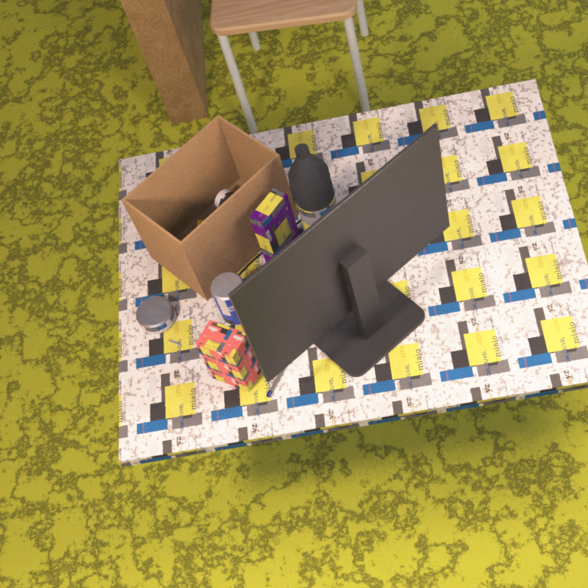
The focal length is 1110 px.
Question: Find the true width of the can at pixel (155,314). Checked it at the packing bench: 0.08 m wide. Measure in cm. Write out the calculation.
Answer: Real size: about 8.0 cm, as given
So the width is 8.0 cm.
